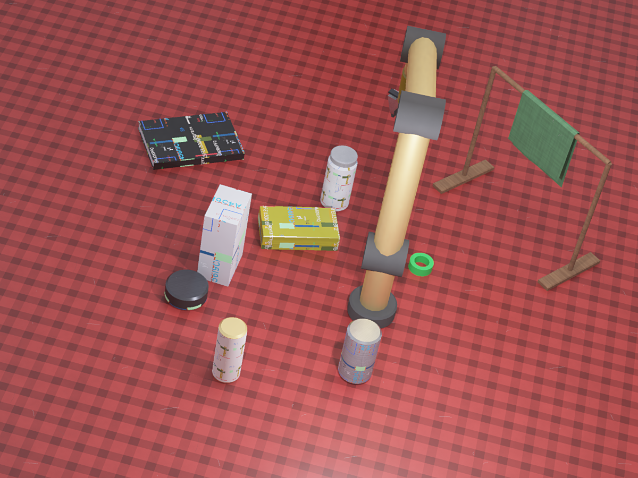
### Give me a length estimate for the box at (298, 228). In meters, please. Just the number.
0.17

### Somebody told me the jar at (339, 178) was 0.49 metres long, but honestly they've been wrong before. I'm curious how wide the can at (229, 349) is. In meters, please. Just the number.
0.05

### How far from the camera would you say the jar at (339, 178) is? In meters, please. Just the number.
3.22

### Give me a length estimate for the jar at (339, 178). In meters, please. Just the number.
0.14

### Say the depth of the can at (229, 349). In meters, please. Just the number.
2.85

